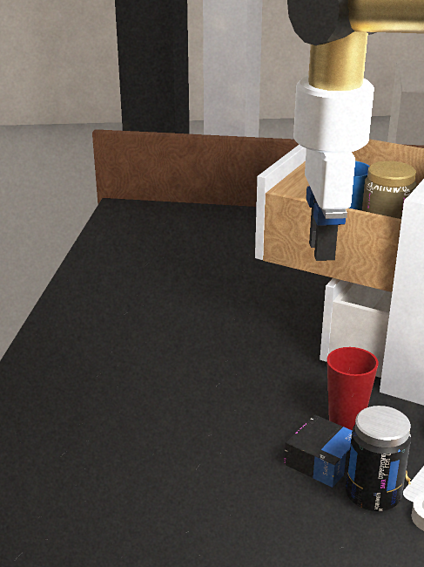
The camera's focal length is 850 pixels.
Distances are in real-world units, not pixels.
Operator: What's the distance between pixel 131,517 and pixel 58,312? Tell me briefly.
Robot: Estimated: 50 cm.
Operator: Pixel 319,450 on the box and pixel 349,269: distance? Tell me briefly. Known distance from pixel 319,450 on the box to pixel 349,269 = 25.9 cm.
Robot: From what you told me, 25.9 cm.
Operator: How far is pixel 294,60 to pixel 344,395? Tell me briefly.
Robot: 321.8 cm
